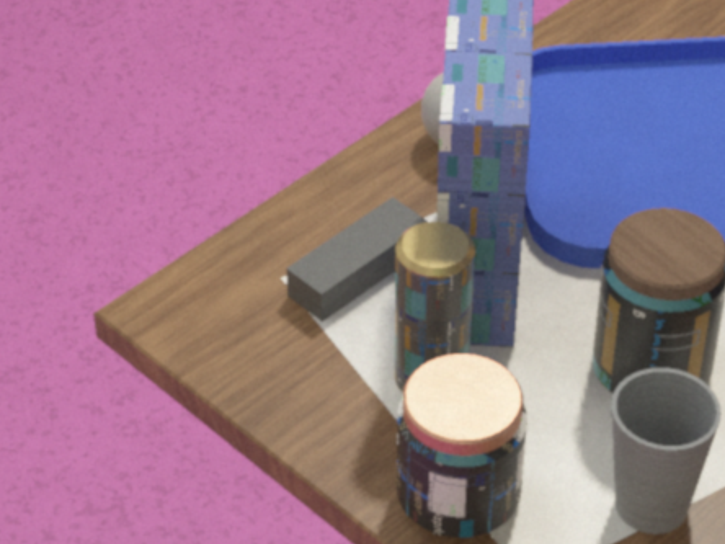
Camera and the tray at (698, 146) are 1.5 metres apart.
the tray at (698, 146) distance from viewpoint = 1.5 metres
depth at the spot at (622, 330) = 1.3 metres
